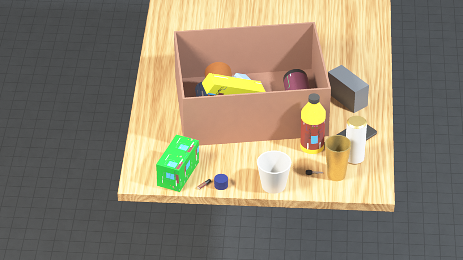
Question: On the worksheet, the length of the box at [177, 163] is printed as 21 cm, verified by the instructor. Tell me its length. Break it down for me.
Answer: True size = 21.0 cm (given)
Answer: 21.0 cm
